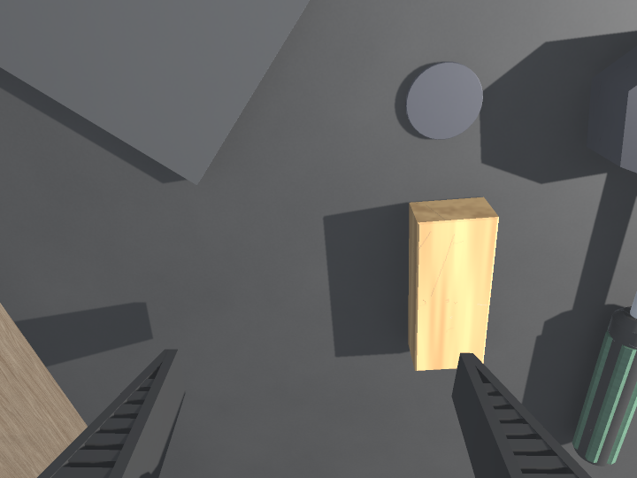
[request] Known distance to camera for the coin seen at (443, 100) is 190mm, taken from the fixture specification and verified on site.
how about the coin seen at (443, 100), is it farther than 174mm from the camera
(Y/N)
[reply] Y
